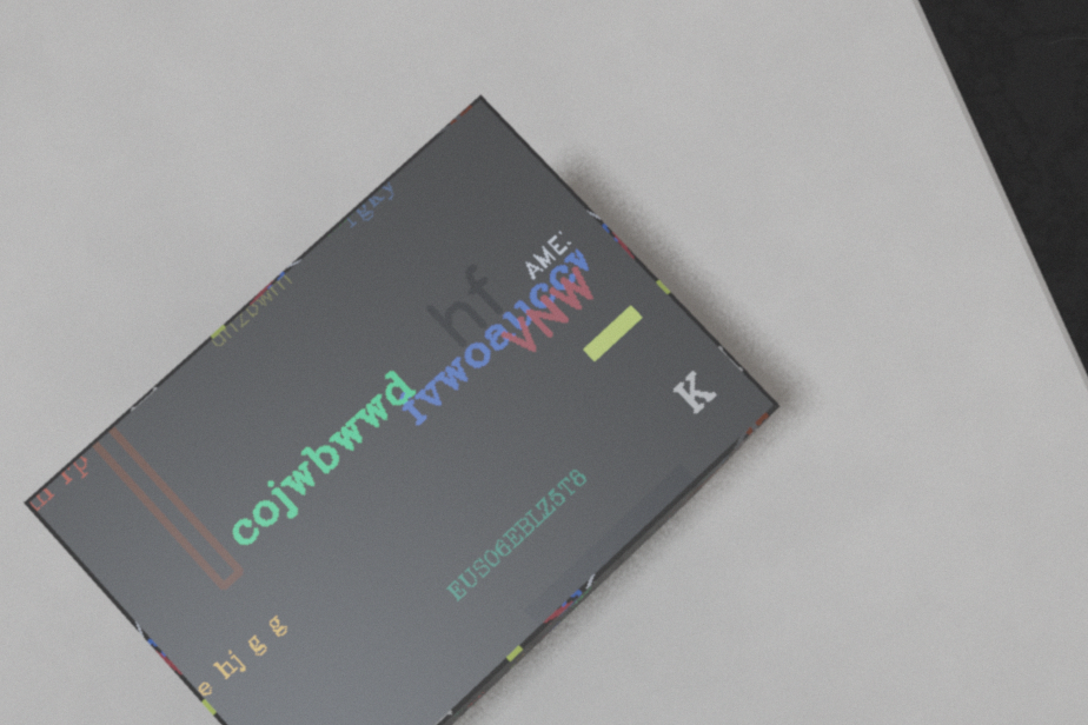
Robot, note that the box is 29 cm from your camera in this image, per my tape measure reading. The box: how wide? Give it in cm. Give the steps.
Depth = 29.0 cm, as given
Opposite edges: (175, 671), (637, 258)
Size in pixels = √((637 - 175)² + (671 - 258)²) = 620 px
Focal length ≈ 2030 px
Physical size = depth · size in pixels / focal length = 29.0 · 620 / 2030 = 8.9 cm
